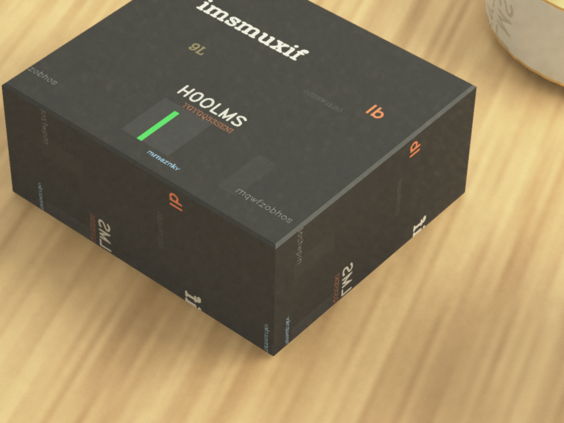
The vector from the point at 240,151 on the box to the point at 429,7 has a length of 135 millimetres.
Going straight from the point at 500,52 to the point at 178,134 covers 134 millimetres.
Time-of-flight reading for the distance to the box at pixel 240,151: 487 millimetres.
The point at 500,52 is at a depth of 583 millimetres.
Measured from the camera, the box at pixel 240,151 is 487 millimetres away.
